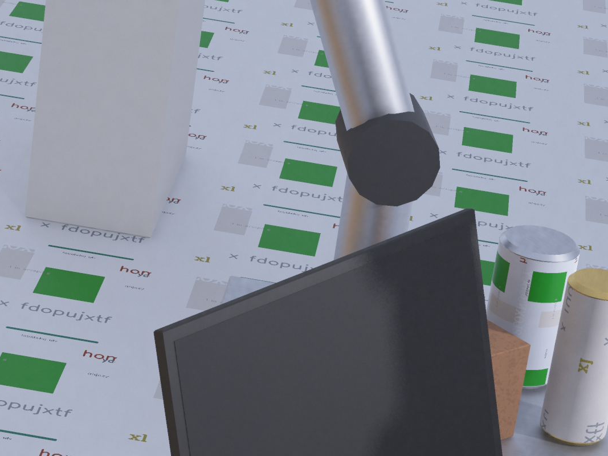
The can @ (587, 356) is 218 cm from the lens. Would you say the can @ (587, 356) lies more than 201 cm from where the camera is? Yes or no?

Yes.

